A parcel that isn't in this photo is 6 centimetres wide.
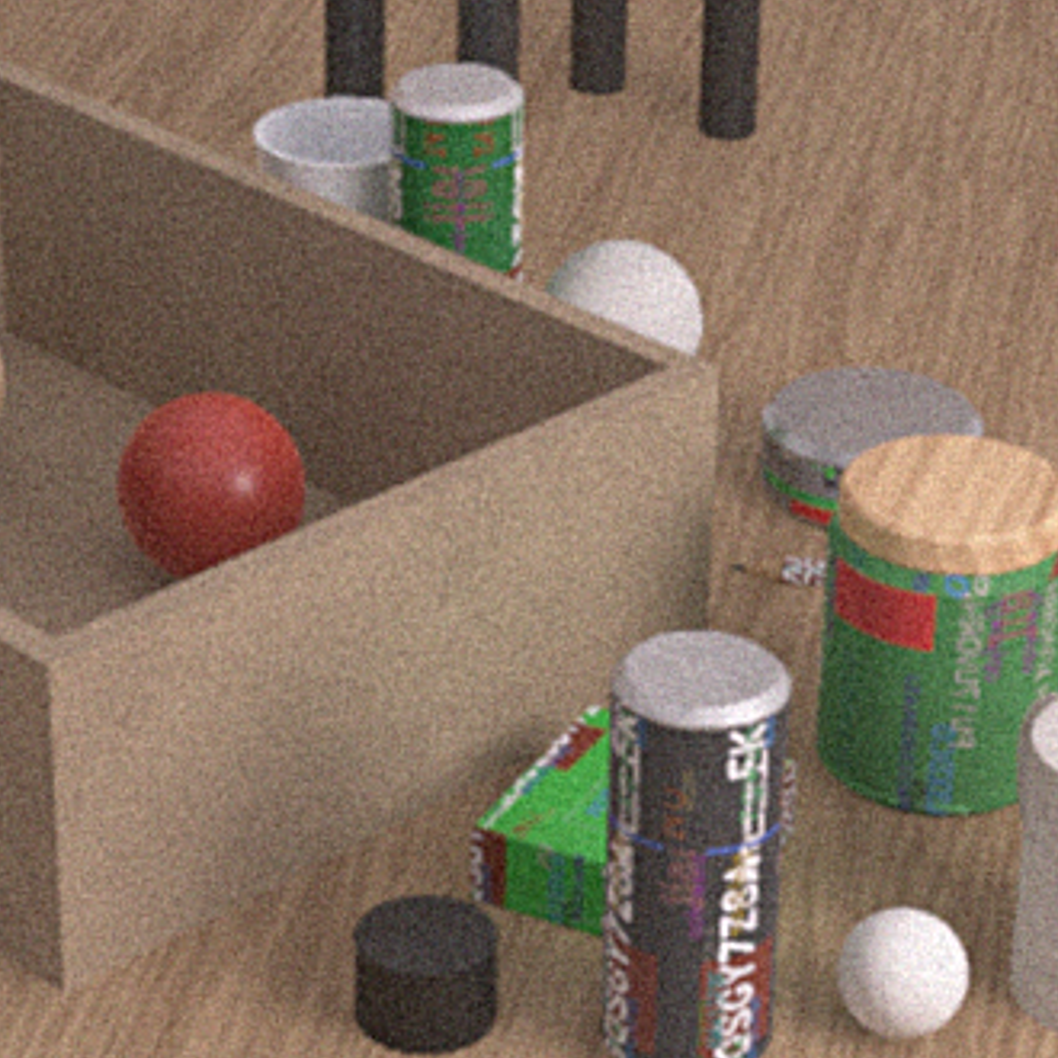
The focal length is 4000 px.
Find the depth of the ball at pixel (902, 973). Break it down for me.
True span ≈ 3.9 cm
Edges: (857, 928), (948, 1018)
Span in pixels = √((948 - 857)² + (1018 - 928)²) = 128 px
Depth = focal length × true span / span in pixels = 4000 × 3.9 / 128 = 121.9 cm
